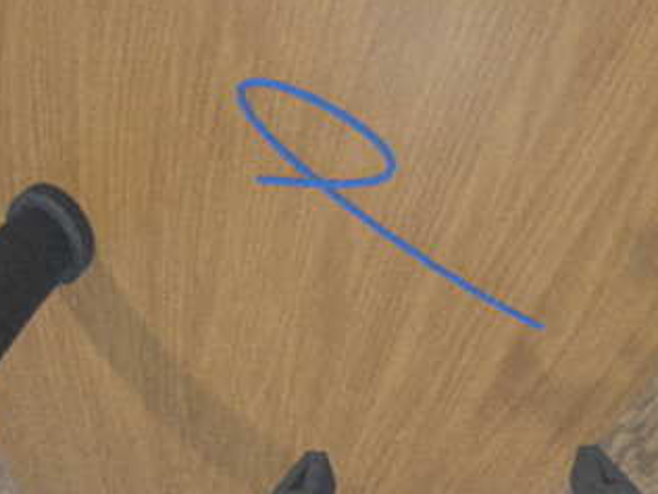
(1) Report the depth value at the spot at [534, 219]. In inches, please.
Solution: I'd say 12.9 inches.
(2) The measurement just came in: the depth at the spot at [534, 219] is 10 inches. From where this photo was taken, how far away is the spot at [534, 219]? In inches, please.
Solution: The depth is 10 inches.
